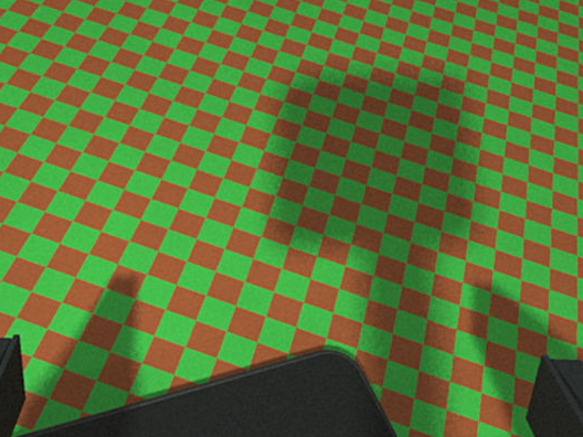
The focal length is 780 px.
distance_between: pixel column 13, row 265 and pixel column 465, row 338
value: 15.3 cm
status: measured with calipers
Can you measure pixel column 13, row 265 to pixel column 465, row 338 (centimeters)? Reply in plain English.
The 3D distance between pixel column 13, row 265 and pixel column 465, row 338 comes to 15.3 cm.
